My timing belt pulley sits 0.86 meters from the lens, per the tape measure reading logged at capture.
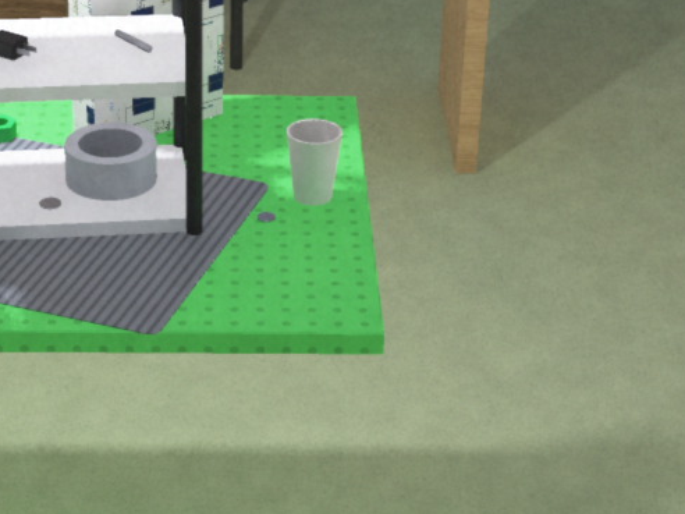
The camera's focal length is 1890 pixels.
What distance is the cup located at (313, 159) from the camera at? Roughly 2.21 meters.
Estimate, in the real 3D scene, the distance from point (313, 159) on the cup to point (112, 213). It comes to 0.24 meters.
